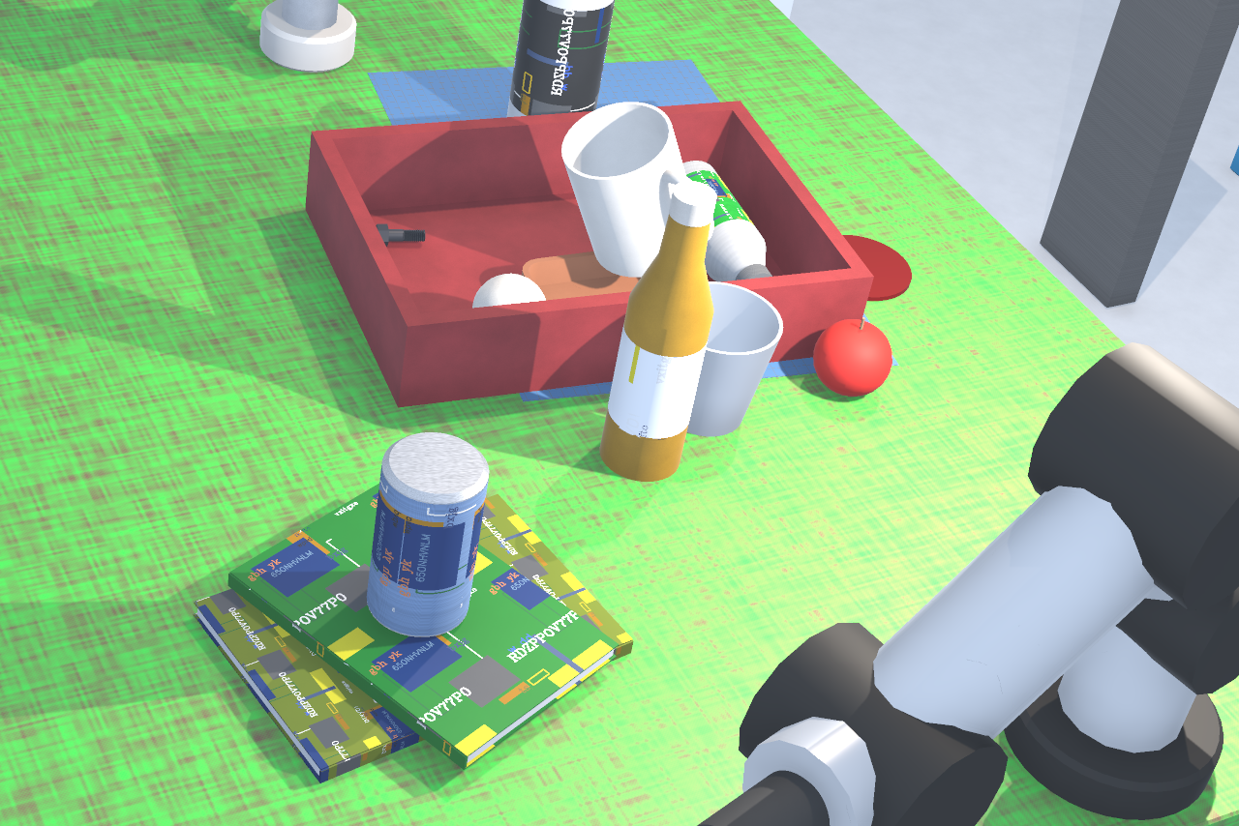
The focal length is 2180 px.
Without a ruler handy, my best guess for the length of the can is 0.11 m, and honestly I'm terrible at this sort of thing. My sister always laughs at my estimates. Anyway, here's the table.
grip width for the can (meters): 0.06
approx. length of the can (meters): 0.13
